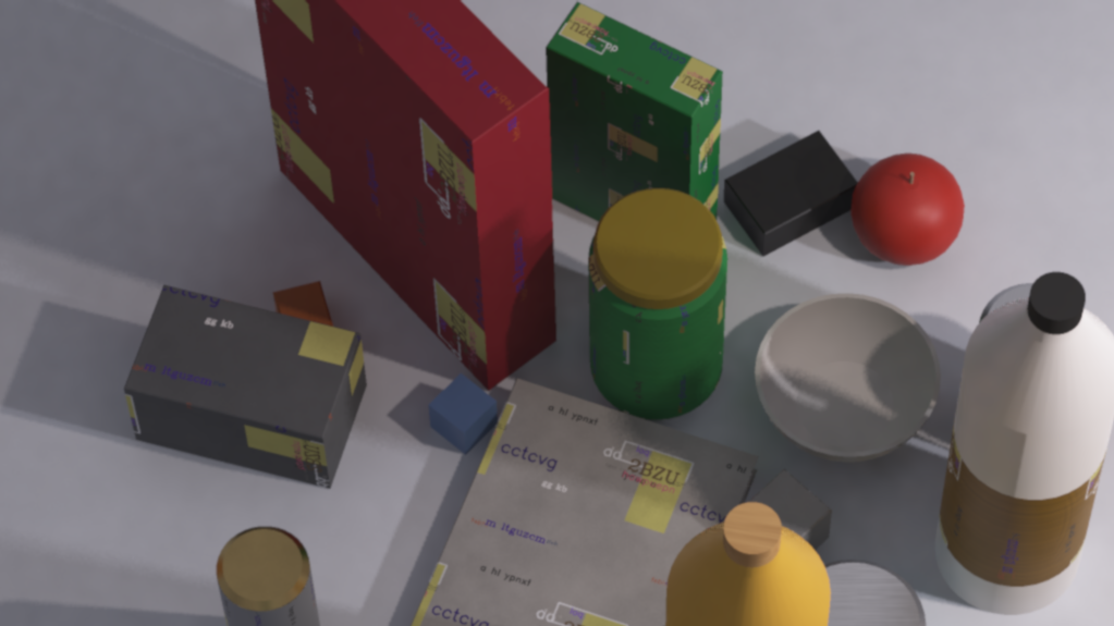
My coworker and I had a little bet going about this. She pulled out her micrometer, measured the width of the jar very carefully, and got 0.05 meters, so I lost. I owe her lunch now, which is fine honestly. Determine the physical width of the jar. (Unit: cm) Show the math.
Real size = 5.0 cm (your figure)
So the width is 5.0 cm.
